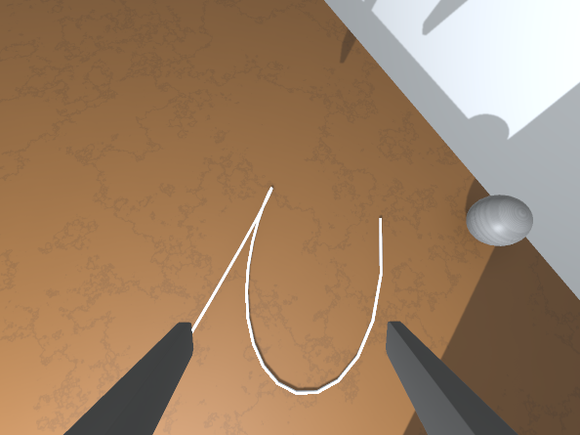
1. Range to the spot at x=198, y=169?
~28.9cm
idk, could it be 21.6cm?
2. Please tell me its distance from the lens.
~28.9cm
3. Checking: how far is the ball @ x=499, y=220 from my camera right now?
~25.2cm
